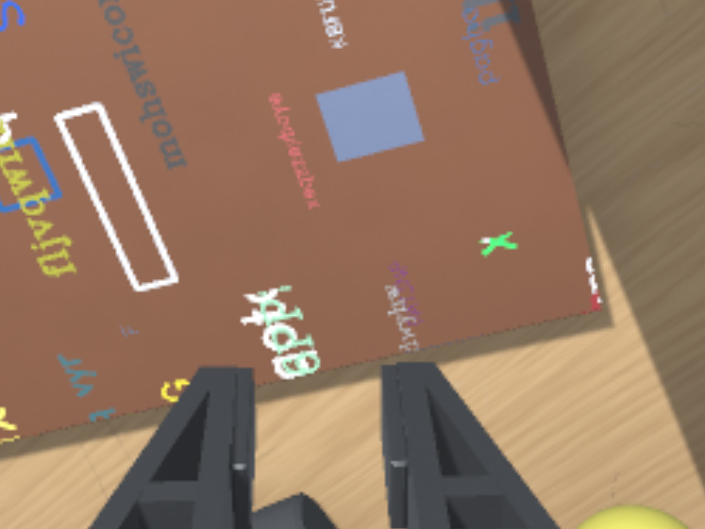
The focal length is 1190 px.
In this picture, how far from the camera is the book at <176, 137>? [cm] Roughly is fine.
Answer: 26 cm
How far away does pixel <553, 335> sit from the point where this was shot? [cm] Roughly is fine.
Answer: 30 cm
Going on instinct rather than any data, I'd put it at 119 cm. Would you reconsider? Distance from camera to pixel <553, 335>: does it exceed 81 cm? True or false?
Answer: False
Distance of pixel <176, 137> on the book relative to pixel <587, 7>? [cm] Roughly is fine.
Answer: 9 cm
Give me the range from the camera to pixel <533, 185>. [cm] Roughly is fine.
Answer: 26 cm
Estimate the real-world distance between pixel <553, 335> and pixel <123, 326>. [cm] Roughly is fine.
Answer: 11 cm
